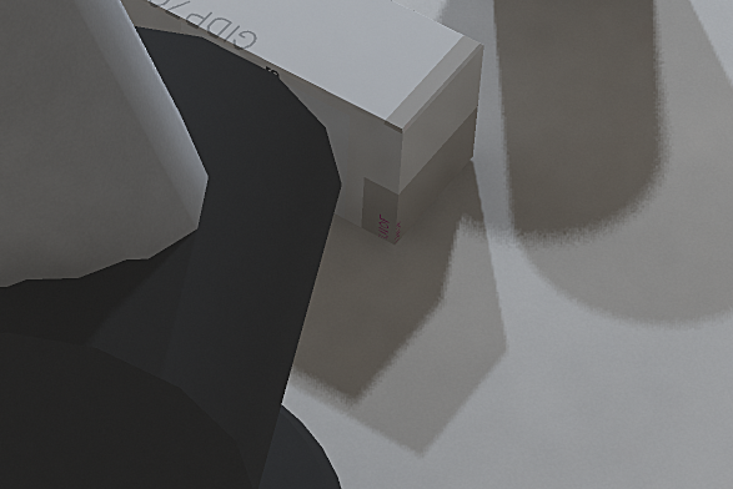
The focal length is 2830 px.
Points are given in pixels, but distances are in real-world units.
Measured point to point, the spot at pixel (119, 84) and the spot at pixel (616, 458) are 22 centimetres apart.
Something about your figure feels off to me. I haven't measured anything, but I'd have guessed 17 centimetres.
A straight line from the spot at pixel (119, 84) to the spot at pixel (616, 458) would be 22 centimetres long.
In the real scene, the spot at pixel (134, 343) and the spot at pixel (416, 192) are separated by 22 centimetres, point to point.
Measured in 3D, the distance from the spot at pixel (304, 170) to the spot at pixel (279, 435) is 10 centimetres.
